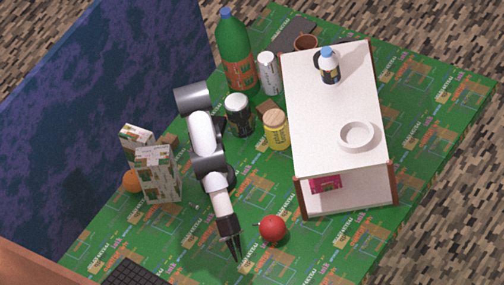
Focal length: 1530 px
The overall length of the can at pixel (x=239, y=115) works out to 0.4 feet.
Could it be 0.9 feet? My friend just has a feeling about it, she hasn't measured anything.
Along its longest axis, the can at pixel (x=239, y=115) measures 0.4 feet.
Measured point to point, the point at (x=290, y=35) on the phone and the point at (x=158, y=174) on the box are 2.2 feet apart.
